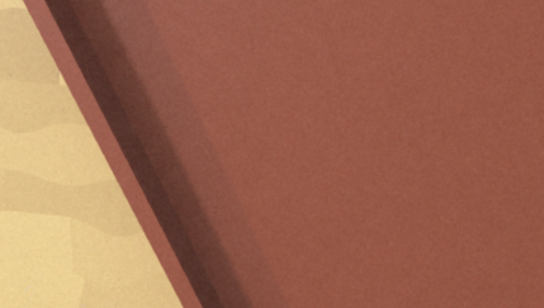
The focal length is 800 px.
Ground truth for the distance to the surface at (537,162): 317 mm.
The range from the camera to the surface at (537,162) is 317 mm.
